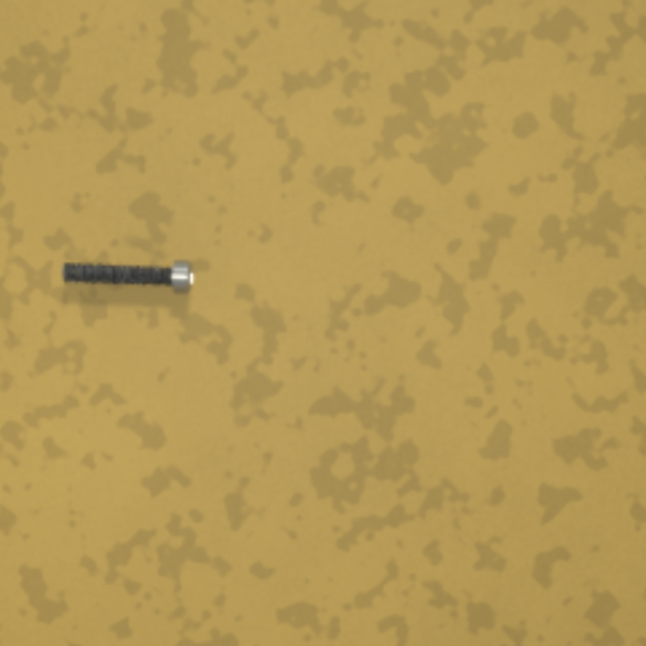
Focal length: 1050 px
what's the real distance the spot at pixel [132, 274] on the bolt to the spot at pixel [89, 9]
3.8 cm.
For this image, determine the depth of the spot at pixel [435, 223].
15.5 cm.
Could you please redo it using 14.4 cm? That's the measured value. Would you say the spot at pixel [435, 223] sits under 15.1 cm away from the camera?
Yes.
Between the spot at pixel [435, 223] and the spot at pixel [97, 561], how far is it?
6.5 cm.
